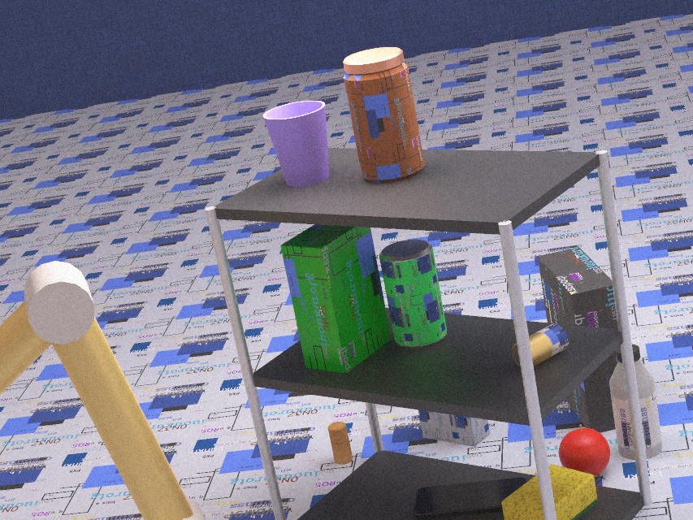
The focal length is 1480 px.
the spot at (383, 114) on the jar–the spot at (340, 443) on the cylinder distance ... 0.57 m
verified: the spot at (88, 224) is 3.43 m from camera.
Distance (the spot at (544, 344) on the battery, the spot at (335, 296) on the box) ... 0.25 m
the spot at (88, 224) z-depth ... 3.43 m
